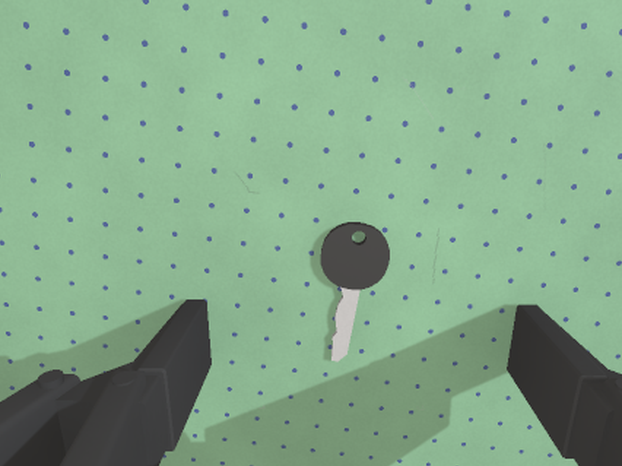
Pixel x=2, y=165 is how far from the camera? 12.4 centimeters
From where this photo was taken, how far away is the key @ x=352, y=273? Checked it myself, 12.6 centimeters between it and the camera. 12.6 centimeters
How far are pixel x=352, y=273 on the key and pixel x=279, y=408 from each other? 5.2 centimeters
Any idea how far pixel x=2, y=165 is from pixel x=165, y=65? 5.3 centimeters
